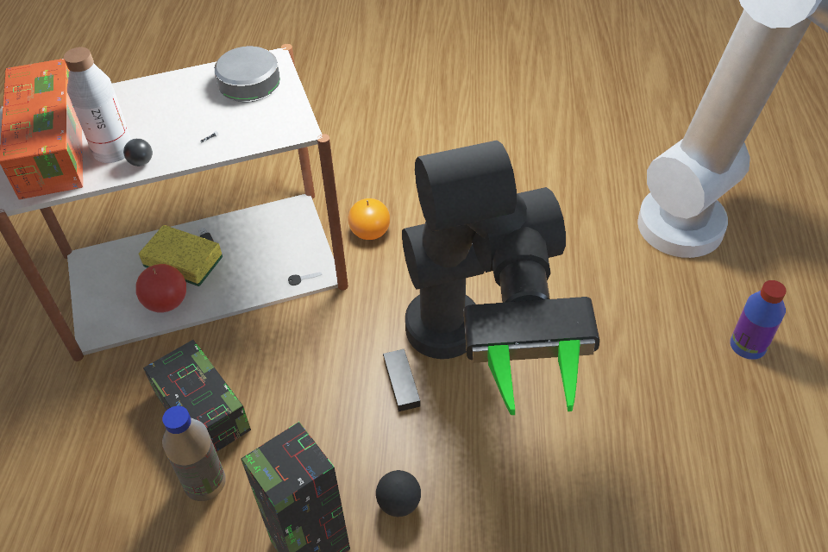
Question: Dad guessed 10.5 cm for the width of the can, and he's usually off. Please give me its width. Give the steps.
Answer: Distance from the camera ~ 114.0 cm
Edges: (217, 80), (277, 68)
Size in pixels = sqrt((277 - 217)**2 + (80 - 68)**2) = 61 px
Focal length ~ 860 px
Real size = distance from the camera * size in pixels / focal length = 114.0 * 61 / 860 = 8.1 cm
